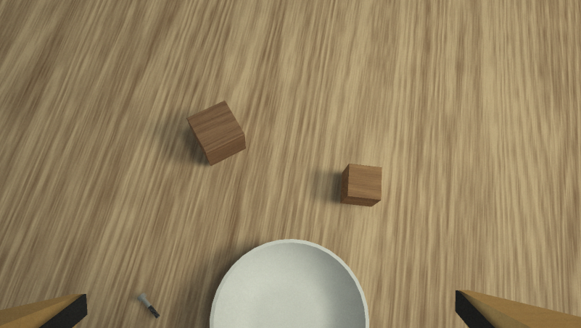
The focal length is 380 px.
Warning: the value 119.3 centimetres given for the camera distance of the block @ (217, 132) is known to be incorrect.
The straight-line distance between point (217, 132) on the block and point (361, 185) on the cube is 13.7 centimetres.
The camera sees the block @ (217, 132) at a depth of 34.1 centimetres.
